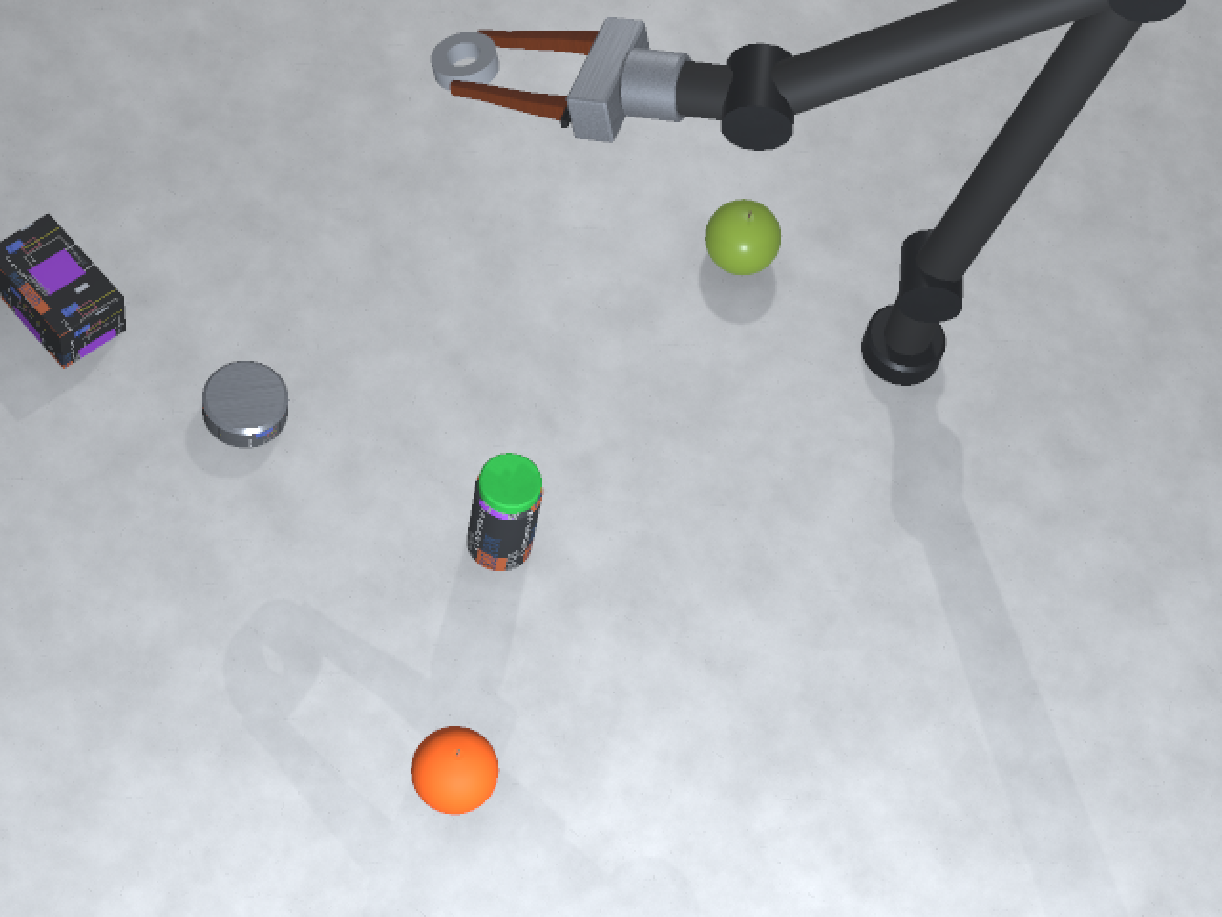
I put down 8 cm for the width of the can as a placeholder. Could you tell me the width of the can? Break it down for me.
Distance ≈ 254.9 cm
Opposite edges: (203, 405), (287, 405)
Apparent size = 287 - 203 = 84 px
Focal length ≈ 2580 px
Real size = distance · apparent size / focal length = 254.9 · 84 / 2580 = 8.3 cm
